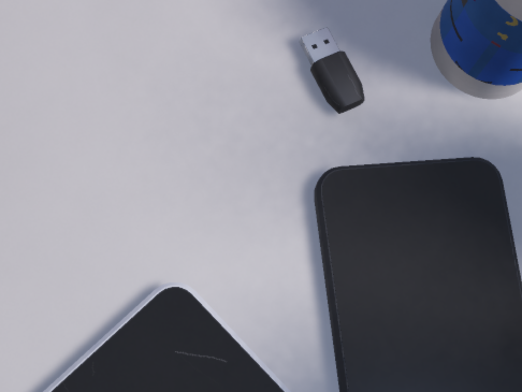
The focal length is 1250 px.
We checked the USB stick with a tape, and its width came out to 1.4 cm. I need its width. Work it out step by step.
Physical size: about 1.4 cm, as given
Answer: 1.4 cm
